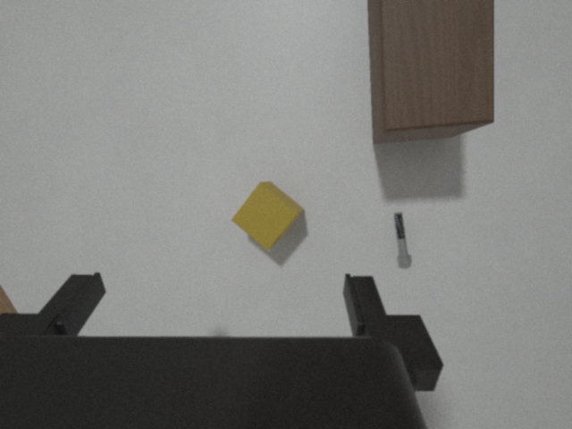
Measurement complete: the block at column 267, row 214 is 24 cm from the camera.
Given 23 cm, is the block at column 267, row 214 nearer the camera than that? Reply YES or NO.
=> NO
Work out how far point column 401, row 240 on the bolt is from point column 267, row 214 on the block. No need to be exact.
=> about 10 cm
